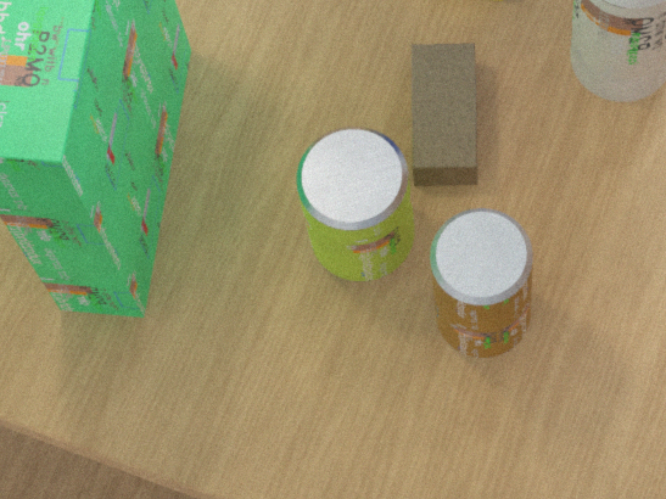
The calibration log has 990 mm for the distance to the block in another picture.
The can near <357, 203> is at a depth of 1280 mm.
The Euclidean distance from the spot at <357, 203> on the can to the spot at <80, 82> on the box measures 222 mm.
